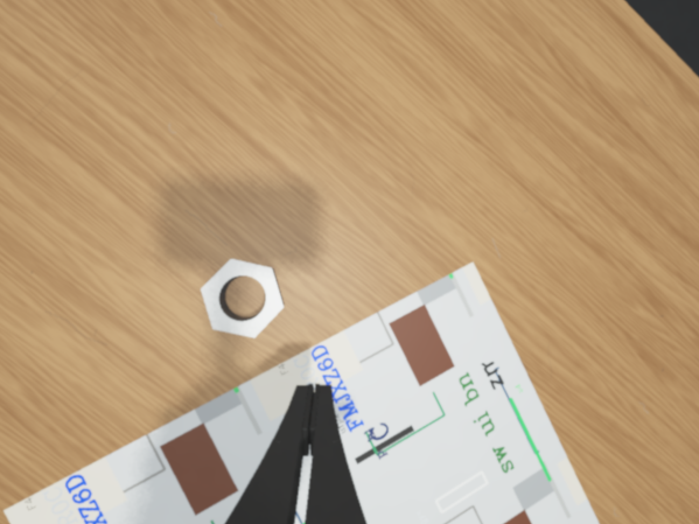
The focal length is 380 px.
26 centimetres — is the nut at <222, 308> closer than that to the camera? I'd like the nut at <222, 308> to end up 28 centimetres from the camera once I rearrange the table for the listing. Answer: yes
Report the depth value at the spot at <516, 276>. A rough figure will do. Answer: 25 centimetres
